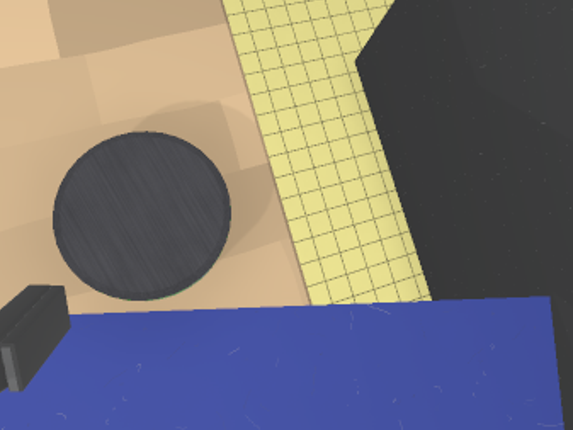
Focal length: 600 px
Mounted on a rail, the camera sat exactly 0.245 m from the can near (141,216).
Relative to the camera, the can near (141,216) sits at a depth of 0.245 m.
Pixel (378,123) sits 0.897 m from the camera.
